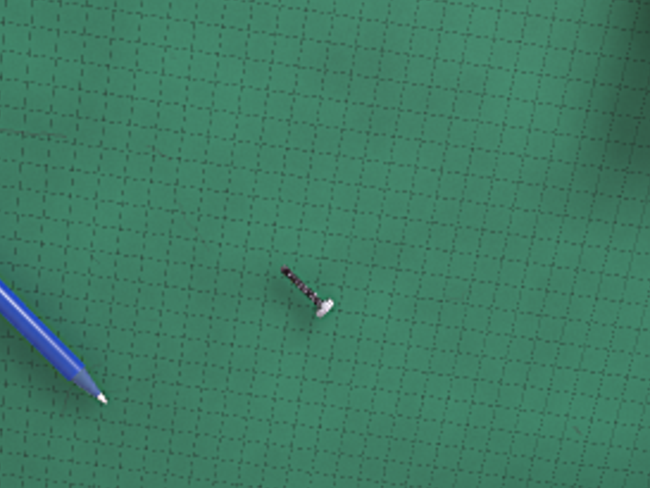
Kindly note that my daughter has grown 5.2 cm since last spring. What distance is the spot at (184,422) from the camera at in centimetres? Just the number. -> 32.4
